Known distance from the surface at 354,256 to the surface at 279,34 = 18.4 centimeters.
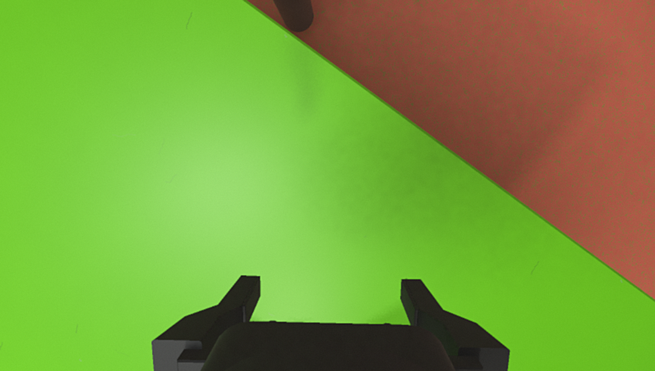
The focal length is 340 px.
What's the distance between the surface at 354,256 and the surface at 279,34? 18.4 centimeters
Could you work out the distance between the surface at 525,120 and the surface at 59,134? About 111.3 centimeters
